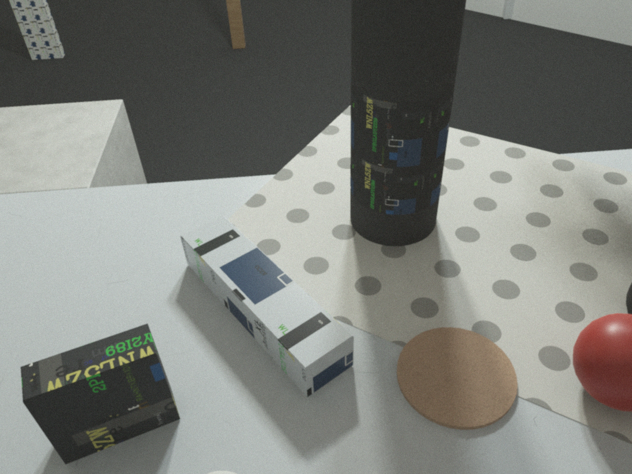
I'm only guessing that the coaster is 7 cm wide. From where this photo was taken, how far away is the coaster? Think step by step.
Physical size ≈ 8.9 cm
Edge pixels: (398, 359), (514, 397)
Apparent size = √((514 − 398)² + (397 − 359)²) = 122 px
Focal length ≈ 570 px
Distance from the camera = focal length × physical size ÷ apparent size = 570 × 8.9 ÷ 122 = 41.6 cm
